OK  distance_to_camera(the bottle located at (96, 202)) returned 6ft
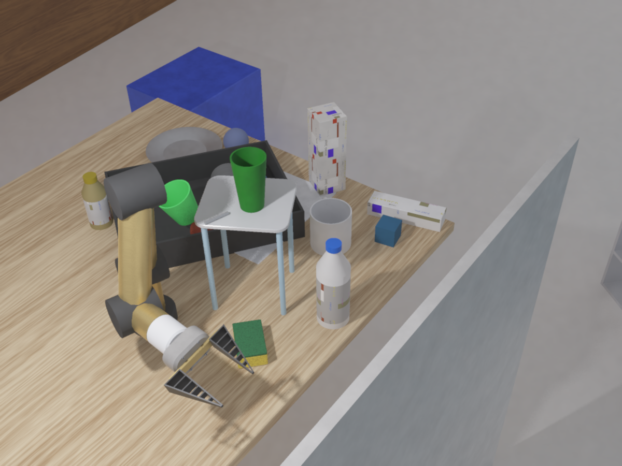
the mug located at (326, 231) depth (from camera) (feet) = 6
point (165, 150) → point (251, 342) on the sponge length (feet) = 3
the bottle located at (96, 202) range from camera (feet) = 6
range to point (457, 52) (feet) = 15
